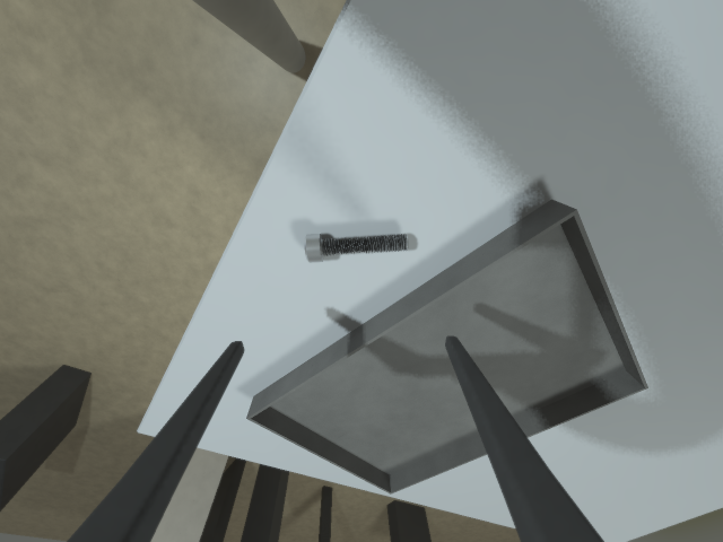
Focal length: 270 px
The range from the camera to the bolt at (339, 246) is 171 millimeters.
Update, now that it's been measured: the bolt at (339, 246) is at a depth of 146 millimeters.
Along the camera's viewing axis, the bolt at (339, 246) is 146 millimeters out.
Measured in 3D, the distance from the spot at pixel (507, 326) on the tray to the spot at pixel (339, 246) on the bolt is 137 millimeters.
